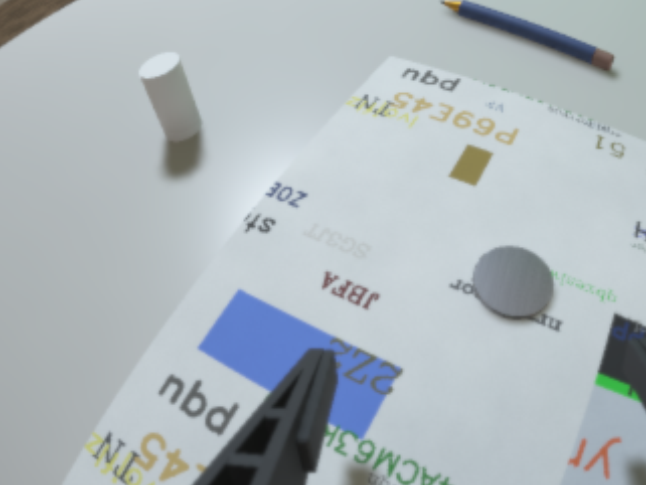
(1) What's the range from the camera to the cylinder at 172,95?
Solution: Looks like 21.3cm.
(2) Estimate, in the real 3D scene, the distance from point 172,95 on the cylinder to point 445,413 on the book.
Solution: Just about 17.9cm.
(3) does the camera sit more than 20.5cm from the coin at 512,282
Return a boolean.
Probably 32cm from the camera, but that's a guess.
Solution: False
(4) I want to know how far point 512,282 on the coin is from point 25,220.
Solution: Looks like 22.9cm.
